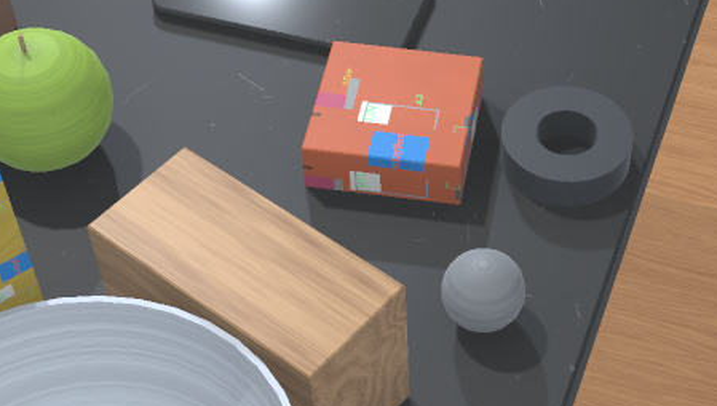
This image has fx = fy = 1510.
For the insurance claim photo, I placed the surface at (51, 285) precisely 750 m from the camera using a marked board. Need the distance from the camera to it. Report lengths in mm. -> I think there's been a mix-up: it looks like 750 millimetres, not 750 m.
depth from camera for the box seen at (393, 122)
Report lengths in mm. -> It's about 772 millimetres away.
